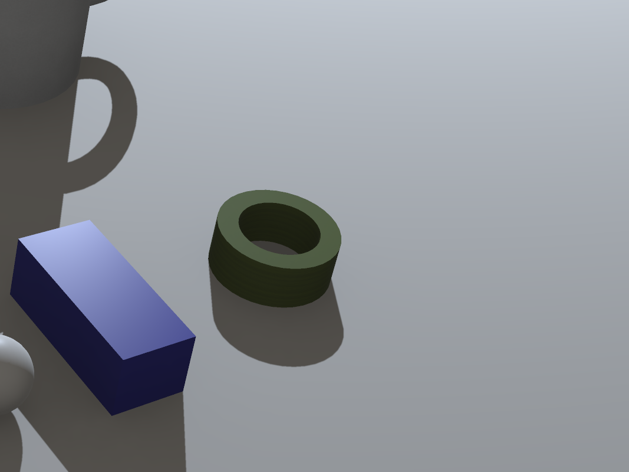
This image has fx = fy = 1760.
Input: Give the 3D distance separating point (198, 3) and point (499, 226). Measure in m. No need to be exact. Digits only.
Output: 0.19
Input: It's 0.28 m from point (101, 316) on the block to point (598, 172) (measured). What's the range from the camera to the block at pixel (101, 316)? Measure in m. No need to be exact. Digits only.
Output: 0.6
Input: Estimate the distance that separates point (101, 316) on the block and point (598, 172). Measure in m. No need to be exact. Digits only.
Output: 0.28
